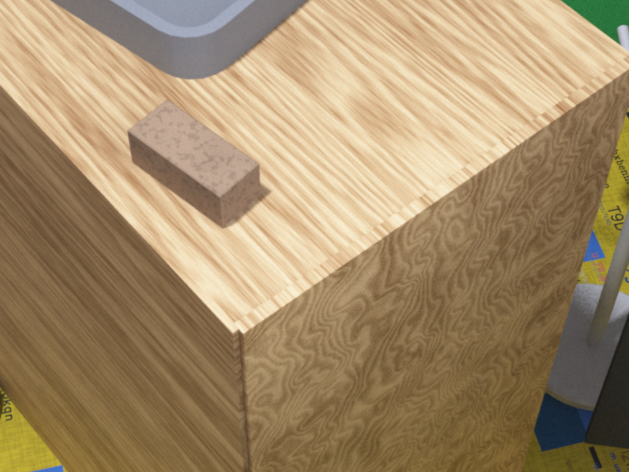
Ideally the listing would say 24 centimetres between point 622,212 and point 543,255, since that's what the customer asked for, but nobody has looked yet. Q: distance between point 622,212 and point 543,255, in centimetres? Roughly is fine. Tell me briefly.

Measured in 3D, the distance from point 622,212 to point 543,255 is 62 centimetres.

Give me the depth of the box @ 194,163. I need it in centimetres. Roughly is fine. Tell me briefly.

The distance between the lens and the box @ 194,163 is 65 centimetres.

